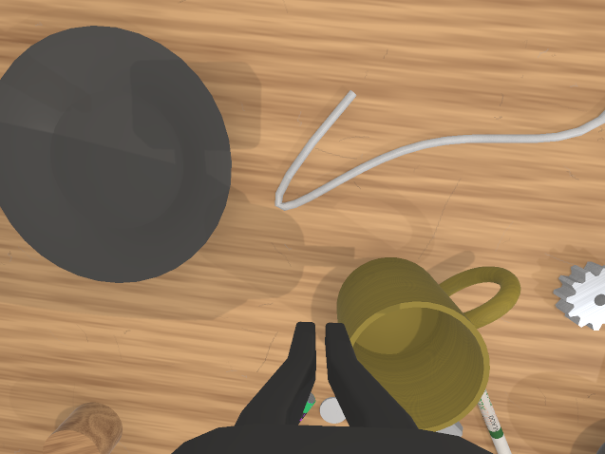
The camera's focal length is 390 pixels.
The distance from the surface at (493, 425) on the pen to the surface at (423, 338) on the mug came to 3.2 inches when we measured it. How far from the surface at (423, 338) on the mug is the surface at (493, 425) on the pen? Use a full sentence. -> In the real scene, the surface at (493, 425) on the pen and the surface at (423, 338) on the mug are separated by 3.2 inches, point to point.
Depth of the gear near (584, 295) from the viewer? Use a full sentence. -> Seen from the camera, the gear near (584, 295) lies at a depth of 9.8 inches.
